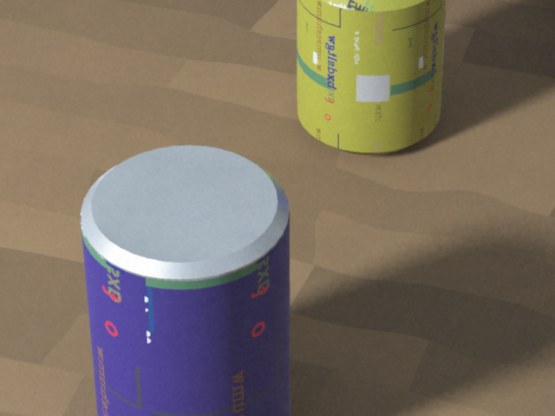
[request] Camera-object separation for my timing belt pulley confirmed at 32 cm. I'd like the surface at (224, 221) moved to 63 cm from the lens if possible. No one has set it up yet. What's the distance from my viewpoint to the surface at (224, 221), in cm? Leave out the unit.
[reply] 72
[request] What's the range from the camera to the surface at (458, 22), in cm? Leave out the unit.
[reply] 101
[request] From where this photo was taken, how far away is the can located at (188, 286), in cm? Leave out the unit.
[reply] 71
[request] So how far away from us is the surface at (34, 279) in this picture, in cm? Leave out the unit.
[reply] 87
